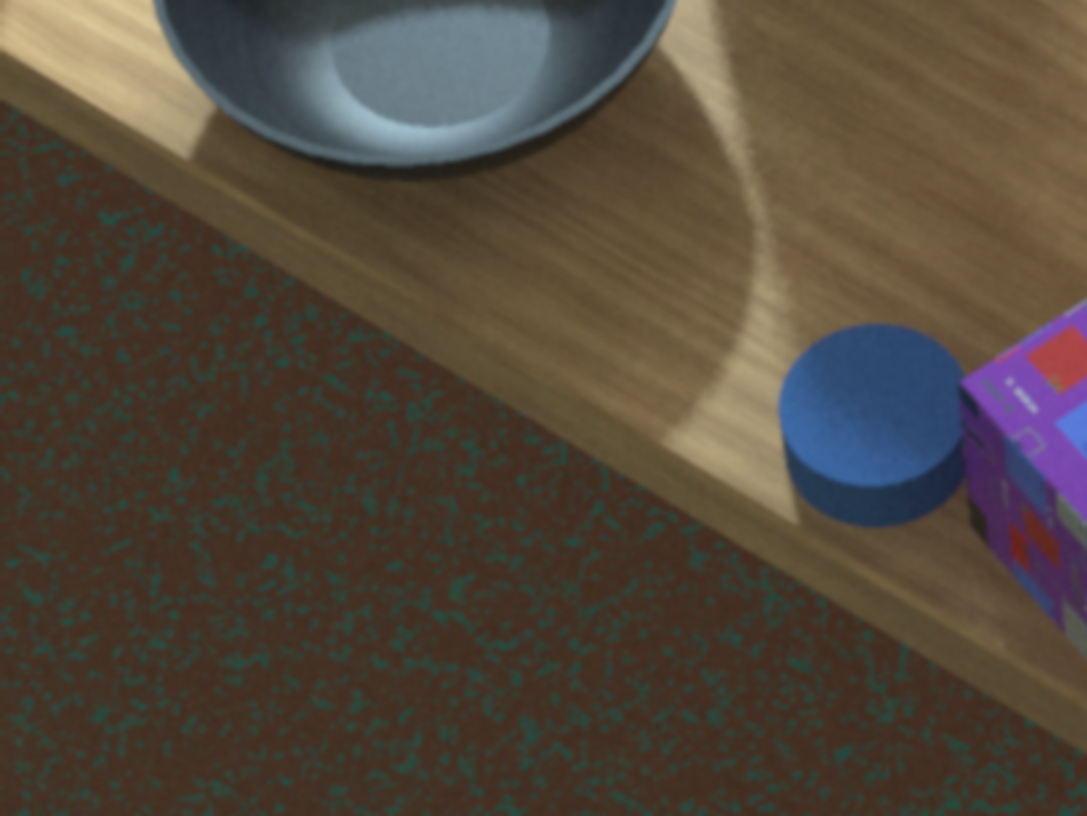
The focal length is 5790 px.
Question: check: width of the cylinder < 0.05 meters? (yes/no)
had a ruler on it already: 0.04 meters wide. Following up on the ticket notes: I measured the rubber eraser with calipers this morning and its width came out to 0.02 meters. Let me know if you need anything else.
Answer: Yes.

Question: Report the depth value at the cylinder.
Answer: 1.29 meters.

